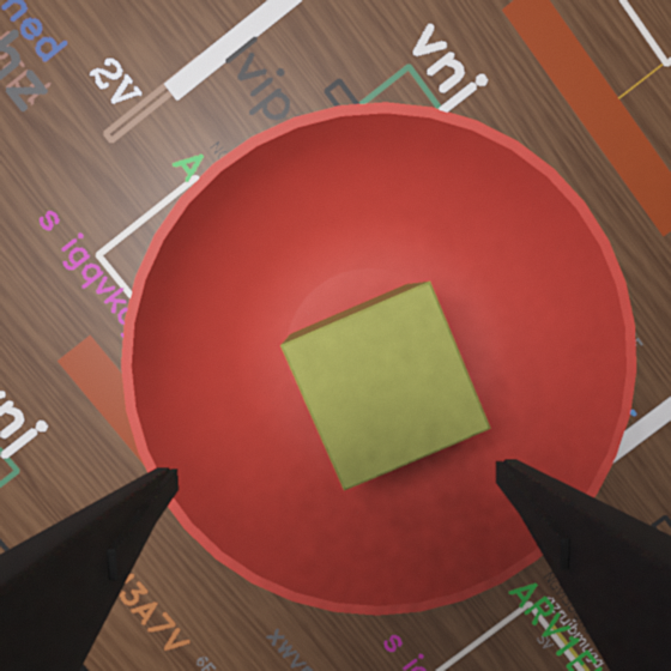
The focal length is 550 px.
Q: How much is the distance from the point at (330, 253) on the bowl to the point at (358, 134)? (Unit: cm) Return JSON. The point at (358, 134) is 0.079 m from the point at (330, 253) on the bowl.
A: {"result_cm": 7.9}
